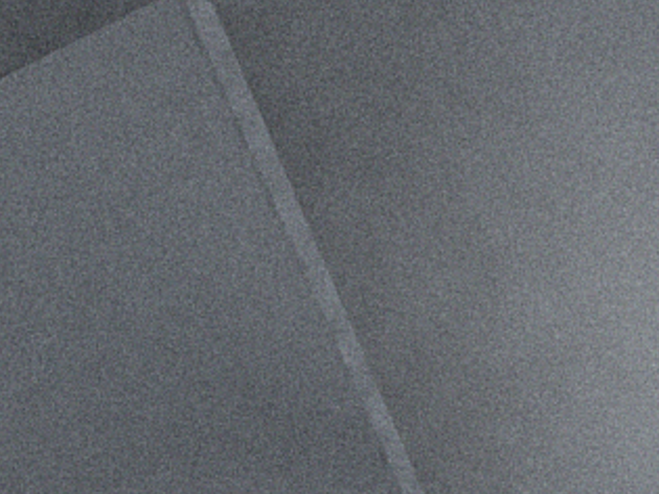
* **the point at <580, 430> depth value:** 6.7 inches
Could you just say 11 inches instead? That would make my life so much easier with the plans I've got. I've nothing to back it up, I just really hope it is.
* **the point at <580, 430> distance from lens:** 6.7 inches
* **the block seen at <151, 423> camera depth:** 3.7 inches
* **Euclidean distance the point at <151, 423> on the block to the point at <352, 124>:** 3 inches
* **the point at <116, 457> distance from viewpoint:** 3.8 inches
